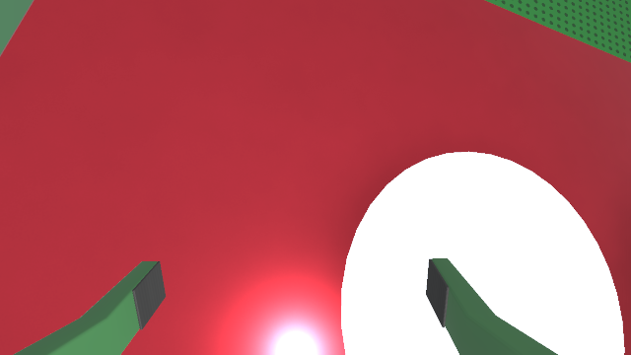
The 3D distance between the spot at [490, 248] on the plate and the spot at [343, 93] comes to 132 millimetres.
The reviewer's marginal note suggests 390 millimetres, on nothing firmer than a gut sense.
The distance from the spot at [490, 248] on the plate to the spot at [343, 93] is 132 millimetres.
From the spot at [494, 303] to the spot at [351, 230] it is 96 millimetres.
